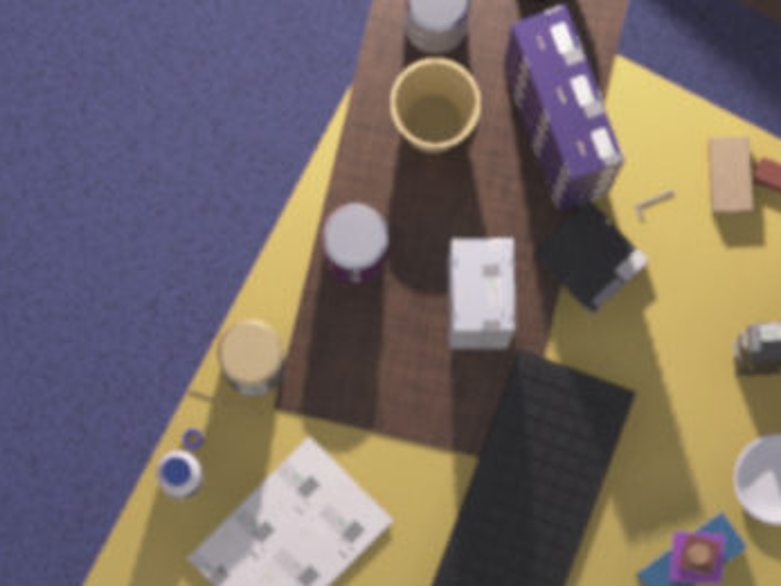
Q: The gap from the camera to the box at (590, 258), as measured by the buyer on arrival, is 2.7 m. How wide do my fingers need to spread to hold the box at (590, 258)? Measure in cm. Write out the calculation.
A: Distance from the camera: about 270.0 cm (your figure)
Opposite edges: (561, 226), (619, 288)
Apparent span = sqrt((619 - 561)^2 + (288 - 226)^2) = 85 px
Focal length: about 3380 px
Real span = distance from the camera * apparent span / focal length = 270.0 * 85 / 3380 = 6.8 cm
